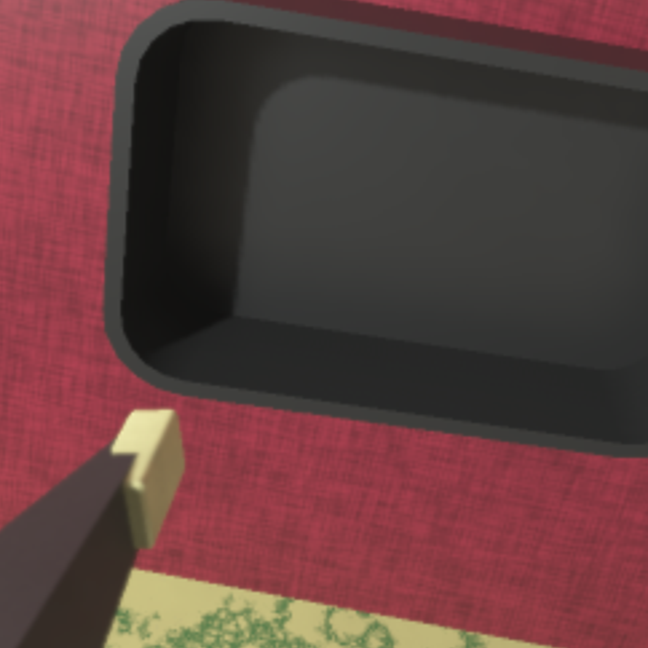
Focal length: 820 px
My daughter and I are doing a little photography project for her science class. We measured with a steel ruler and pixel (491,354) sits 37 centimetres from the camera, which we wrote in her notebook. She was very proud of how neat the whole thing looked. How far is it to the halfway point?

It works out to 18.5 centimetres.

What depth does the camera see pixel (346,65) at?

The depth is 31.6 centimetres.

